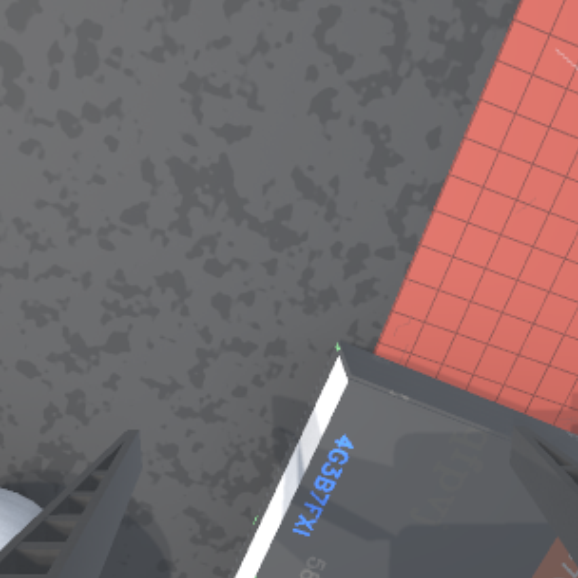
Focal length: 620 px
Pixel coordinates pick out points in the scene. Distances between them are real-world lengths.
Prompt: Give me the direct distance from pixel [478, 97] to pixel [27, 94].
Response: approximately 0.12m

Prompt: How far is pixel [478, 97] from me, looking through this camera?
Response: approximately 0.18m

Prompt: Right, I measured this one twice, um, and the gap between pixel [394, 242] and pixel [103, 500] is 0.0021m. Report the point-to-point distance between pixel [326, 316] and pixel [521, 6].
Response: approximately 0.1m

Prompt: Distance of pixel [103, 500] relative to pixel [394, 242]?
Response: Roughly 0.11m. The 0.0021m figure must have the wrong number or unit.

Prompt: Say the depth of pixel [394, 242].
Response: approximately 0.18m

